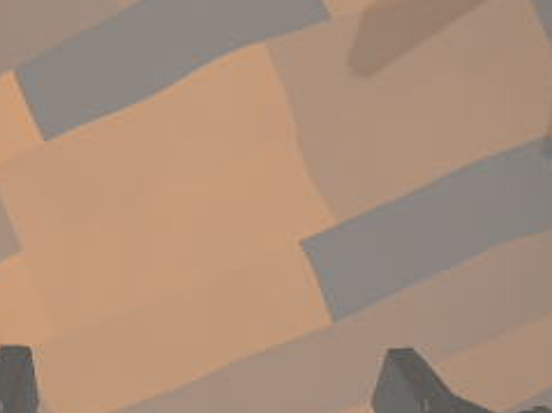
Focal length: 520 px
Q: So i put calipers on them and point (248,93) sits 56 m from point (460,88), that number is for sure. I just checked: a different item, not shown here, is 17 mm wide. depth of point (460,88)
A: 130 mm
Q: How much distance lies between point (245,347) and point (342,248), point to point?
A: 35 mm
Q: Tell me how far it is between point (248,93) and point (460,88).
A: It looks closer to 56 mm, so I'd double-check that 56 m.
